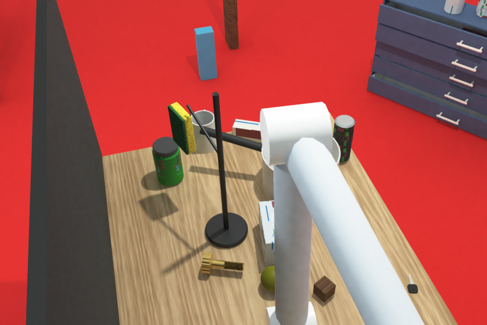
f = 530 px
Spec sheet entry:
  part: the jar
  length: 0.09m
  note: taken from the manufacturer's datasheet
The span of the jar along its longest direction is 0.09m.
